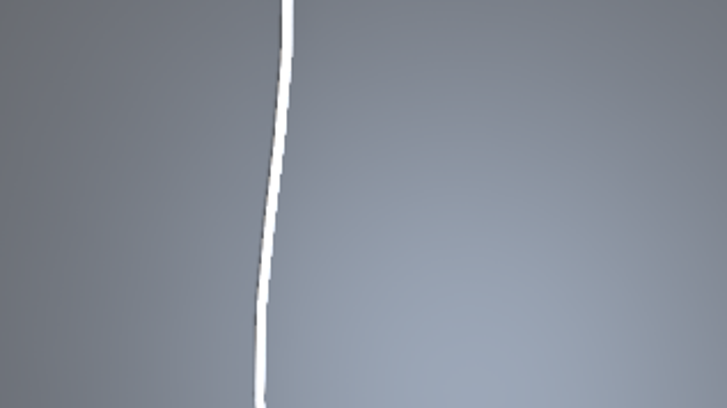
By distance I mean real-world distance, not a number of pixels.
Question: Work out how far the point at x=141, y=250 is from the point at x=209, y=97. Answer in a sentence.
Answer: The direct distance between the point at x=141, y=250 and the point at x=209, y=97 works out to 6.6 centimeters.

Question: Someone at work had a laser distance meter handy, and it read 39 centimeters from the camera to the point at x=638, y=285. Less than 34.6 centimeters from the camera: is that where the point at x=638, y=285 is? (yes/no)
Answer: no

